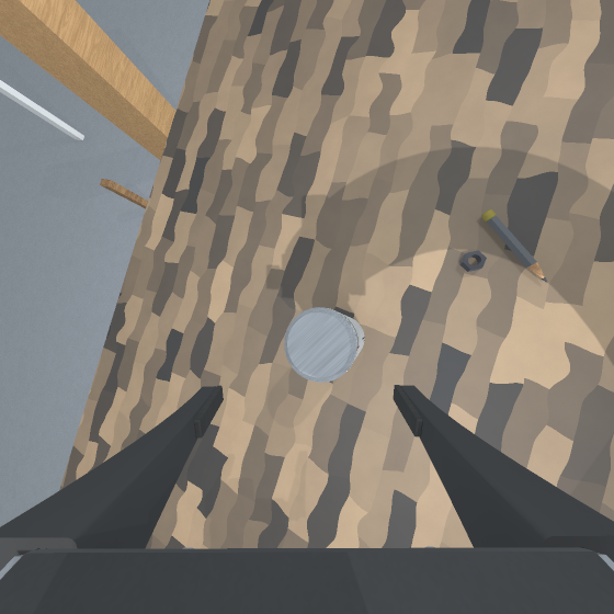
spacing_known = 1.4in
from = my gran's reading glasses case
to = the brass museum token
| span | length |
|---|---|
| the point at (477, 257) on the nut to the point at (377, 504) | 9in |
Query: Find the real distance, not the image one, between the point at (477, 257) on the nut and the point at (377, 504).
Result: 9in
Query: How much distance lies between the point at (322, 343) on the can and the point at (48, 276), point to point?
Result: 72.5in
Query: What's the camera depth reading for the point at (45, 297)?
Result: 49.6in
